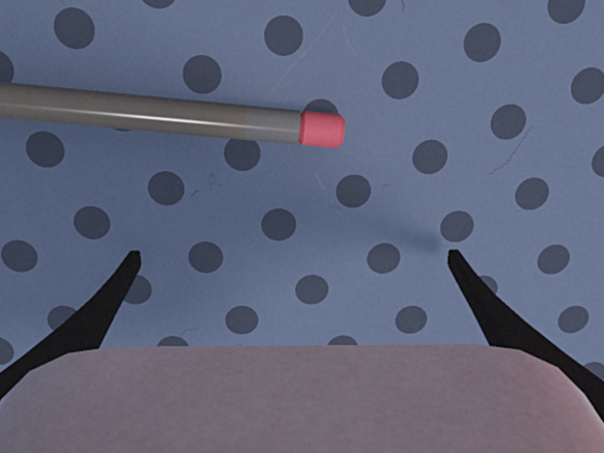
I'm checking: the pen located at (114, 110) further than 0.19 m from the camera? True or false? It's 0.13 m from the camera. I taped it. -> false
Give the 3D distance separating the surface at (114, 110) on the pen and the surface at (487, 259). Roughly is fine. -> Straight line: 0.09 m.
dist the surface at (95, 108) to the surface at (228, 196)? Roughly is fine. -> Straight line: 0.03 m.
